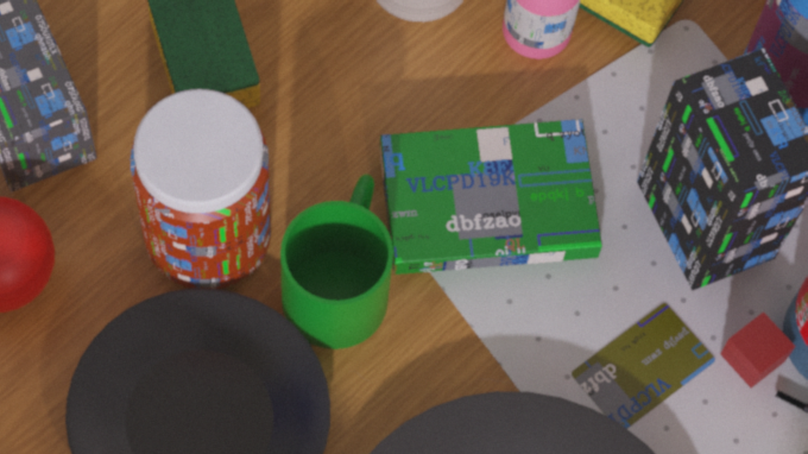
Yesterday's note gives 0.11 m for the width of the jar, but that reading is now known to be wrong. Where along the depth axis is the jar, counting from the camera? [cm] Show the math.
True size ≈ 8.5 cm
Opposite edges: (135, 191), (268, 186)
Size in the image = √((268 − 135)² + (191 − 186)²) = 133 px
Focal length ≈ 2020 px
Depth = focal length × true size ÷ size in the image = 2020 × 8.5 ÷ 133 = 129.1 cm
